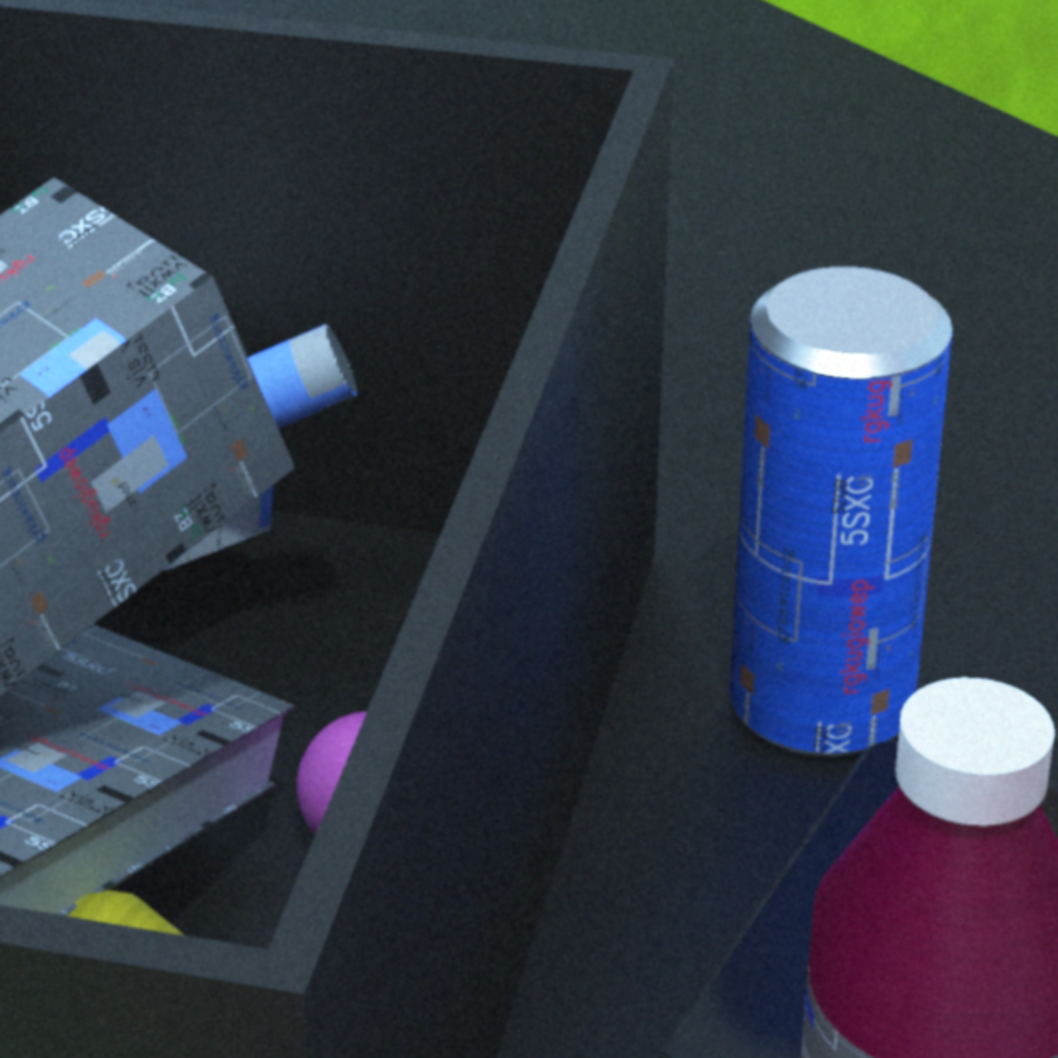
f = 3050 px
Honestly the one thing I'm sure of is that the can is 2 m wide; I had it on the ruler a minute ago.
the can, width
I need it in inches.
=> 2 m can't be right. It looks like about 2 in.
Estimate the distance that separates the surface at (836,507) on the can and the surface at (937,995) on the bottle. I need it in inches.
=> 8.7 in
